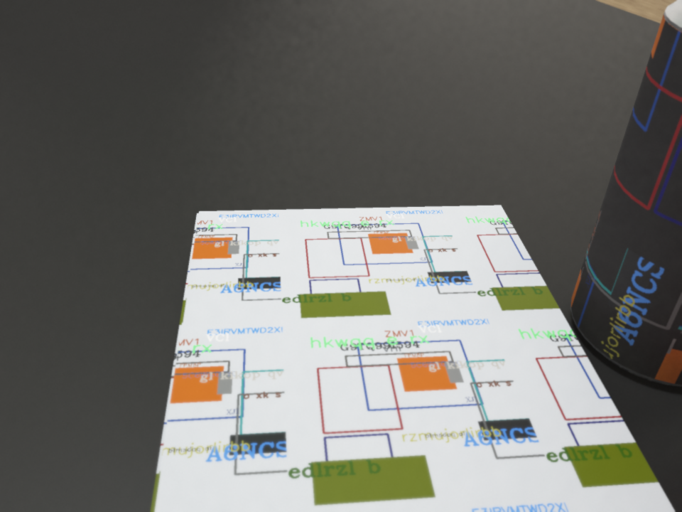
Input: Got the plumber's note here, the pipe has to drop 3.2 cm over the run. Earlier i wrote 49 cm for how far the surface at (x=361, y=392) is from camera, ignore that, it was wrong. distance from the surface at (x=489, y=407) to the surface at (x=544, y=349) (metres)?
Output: 0.035
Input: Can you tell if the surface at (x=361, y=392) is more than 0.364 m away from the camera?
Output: nope
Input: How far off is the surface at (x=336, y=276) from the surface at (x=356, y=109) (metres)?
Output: 0.205
